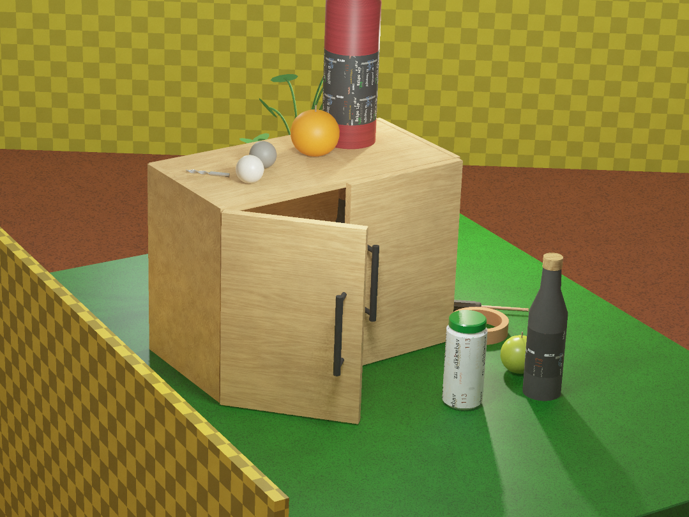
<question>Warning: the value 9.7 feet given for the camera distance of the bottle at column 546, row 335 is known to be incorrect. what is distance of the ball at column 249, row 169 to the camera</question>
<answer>Approx. 9 feet.</answer>
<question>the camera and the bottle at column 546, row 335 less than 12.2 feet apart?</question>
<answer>Yes.</answer>
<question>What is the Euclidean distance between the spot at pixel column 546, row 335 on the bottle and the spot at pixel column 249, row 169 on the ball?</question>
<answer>Approx. 1.7 feet.</answer>
